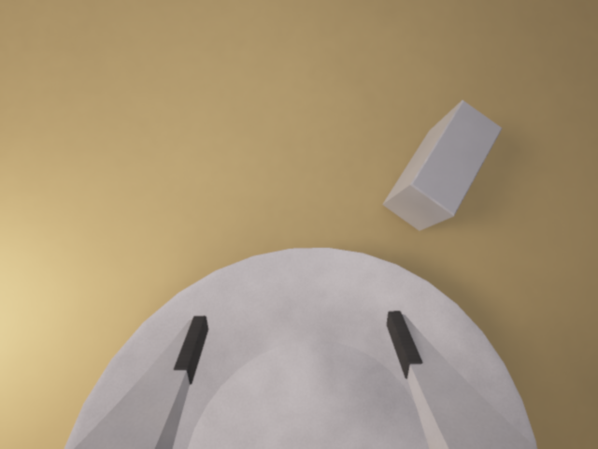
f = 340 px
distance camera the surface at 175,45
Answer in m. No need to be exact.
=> 0.22 metres
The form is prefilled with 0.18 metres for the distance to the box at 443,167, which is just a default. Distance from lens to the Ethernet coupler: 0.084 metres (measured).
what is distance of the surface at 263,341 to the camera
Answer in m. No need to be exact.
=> 0.18 metres
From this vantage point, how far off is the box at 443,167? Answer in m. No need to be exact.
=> 0.19 metres
